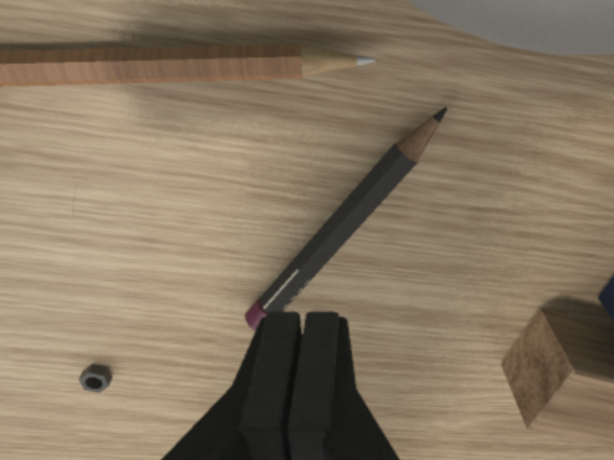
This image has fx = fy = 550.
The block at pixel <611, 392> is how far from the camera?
about 181 mm
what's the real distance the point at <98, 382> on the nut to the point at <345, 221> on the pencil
about 121 mm
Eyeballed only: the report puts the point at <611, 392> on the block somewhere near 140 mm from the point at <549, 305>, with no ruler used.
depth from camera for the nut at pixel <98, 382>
about 223 mm
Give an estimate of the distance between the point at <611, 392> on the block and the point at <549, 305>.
about 38 mm
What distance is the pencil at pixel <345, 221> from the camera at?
about 176 mm
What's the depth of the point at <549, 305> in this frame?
about 205 mm
